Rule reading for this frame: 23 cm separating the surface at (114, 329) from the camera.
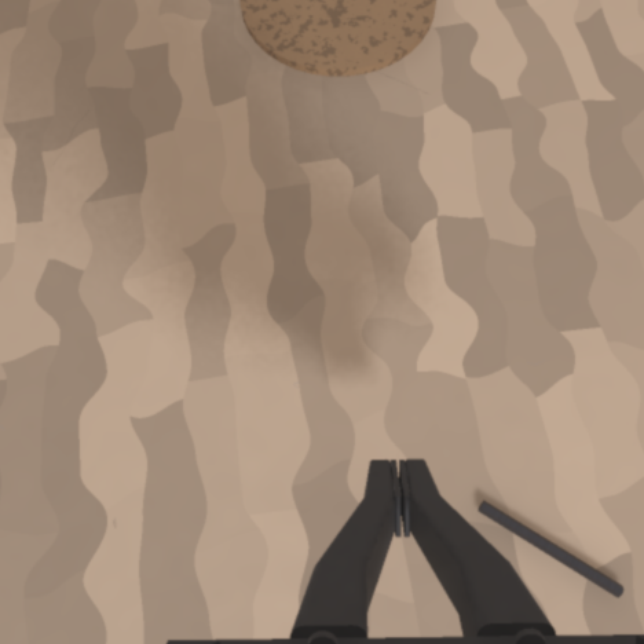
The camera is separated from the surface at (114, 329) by 23 cm.
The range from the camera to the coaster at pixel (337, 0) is 28 cm.
